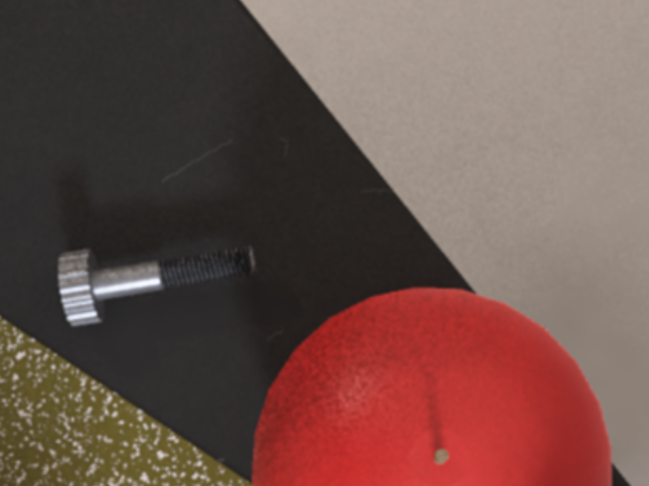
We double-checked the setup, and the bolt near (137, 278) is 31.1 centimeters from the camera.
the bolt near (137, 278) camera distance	31.1 centimeters
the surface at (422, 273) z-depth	32.1 centimeters
